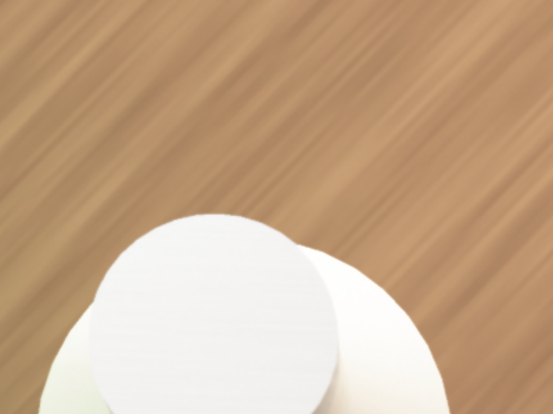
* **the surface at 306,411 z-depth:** 0.441 m.
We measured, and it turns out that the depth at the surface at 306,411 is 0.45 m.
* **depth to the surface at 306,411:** 0.45 m.
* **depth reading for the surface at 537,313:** 0.69 m.
